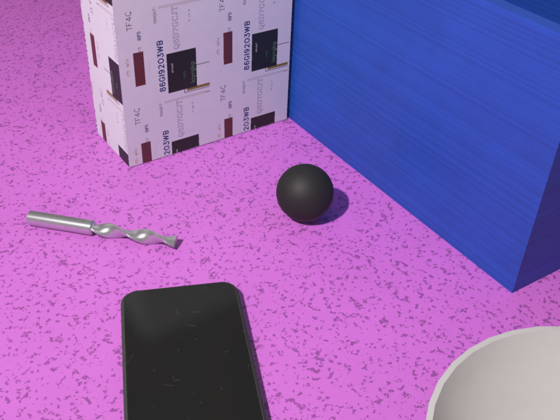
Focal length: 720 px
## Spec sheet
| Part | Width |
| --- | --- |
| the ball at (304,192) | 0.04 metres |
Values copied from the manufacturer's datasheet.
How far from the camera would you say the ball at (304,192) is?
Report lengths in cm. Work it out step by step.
Physical size ≈ 4.0 cm (your figure)
Endpoints: (284, 212), (325, 172)
Size in pixels = √((325 - 284)² + (212 - 172)²) = 57 px
Distance = focal length × physical size / size in pixels = 720 × 4.0 / 57 = 50.5 cm
